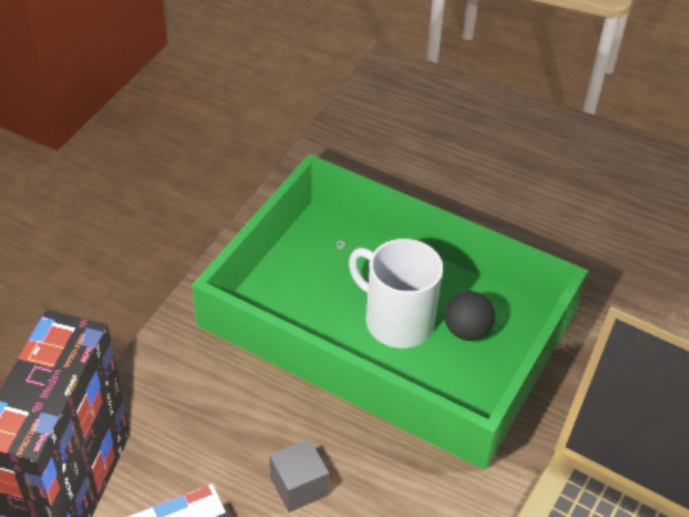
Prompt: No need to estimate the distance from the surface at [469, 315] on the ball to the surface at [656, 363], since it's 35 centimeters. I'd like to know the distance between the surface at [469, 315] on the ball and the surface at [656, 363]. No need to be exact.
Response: 35 centimeters

